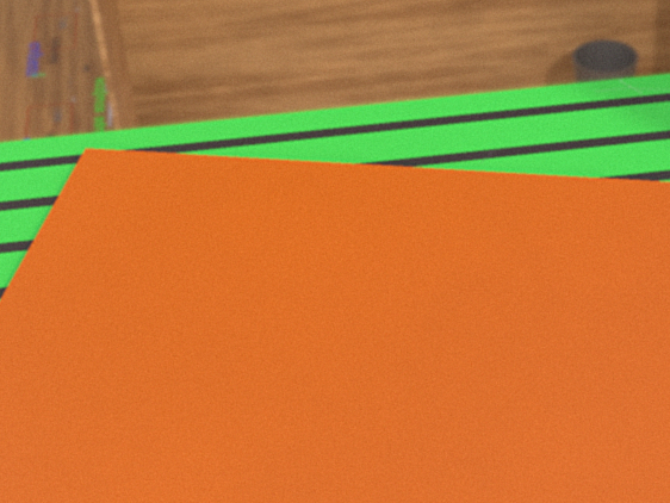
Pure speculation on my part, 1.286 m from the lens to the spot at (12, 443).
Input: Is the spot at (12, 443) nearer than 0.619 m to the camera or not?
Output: yes
